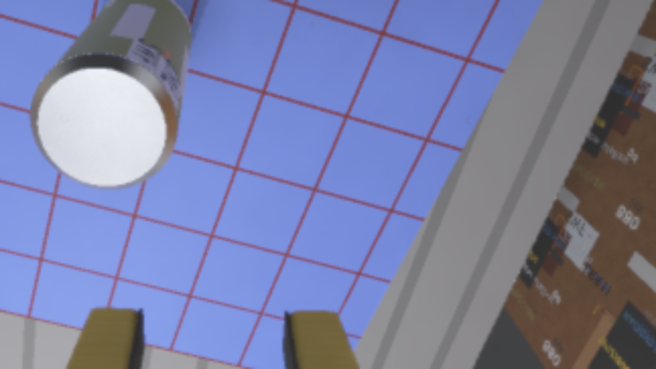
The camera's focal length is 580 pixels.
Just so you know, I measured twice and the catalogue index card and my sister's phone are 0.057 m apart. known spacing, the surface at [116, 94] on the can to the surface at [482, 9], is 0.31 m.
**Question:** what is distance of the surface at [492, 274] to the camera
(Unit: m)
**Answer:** 0.598 m

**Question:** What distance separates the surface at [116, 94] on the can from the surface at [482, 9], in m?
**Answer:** 0.31 m

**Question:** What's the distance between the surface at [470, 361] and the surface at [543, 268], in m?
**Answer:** 0.527 m

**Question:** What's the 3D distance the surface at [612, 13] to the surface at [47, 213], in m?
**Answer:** 0.487 m

